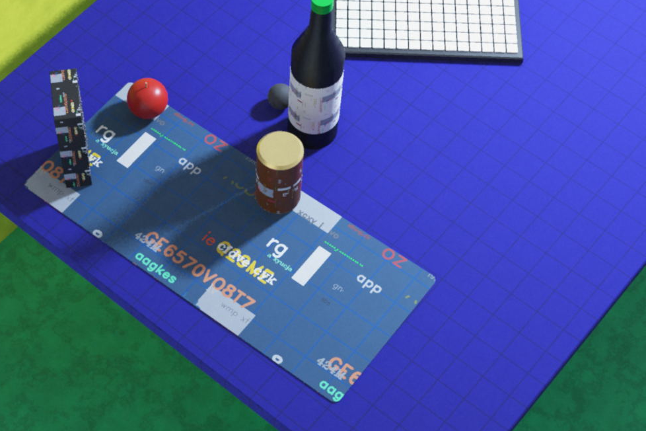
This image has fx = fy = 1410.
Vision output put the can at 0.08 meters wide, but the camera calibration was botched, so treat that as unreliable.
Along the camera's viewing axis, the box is 1.96 meters out.
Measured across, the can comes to 0.06 meters.
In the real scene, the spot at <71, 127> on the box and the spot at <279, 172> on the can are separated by 0.3 meters, point to point.
